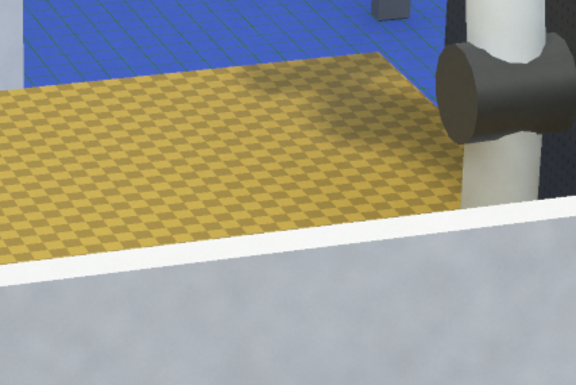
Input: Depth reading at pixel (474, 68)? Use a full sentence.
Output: Along the camera's viewing axis, pixel (474, 68) is 2.33 metres out.
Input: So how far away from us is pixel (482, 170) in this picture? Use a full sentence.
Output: The camera sees pixel (482, 170) at a depth of 2.38 metres.
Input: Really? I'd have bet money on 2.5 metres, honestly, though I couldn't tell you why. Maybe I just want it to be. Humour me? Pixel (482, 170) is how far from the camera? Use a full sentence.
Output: In camera coordinates, pixel (482, 170) has a depth of 2.38 metres.
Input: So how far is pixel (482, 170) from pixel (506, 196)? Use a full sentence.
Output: As the crow flies, pixel (482, 170) to pixel (506, 196) is 0.03 metres.
